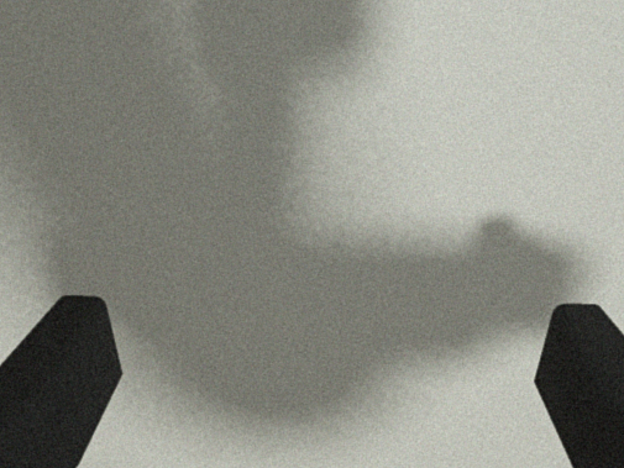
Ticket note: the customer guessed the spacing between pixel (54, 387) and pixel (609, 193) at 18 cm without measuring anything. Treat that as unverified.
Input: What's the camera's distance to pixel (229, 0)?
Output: 11 cm.
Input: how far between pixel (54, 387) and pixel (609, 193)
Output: 12.3 cm.
